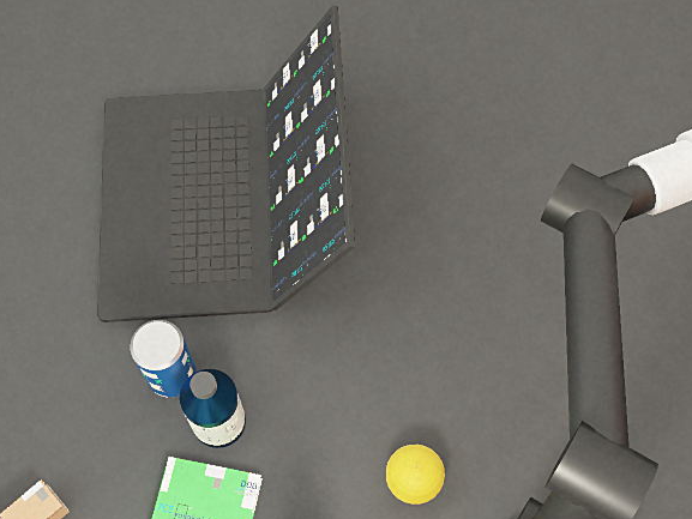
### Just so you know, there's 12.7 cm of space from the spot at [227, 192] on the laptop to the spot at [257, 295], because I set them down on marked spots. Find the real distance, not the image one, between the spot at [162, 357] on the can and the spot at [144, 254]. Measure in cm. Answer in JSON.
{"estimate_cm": 17.3}

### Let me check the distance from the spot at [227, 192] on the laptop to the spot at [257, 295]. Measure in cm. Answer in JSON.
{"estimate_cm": 12.7}

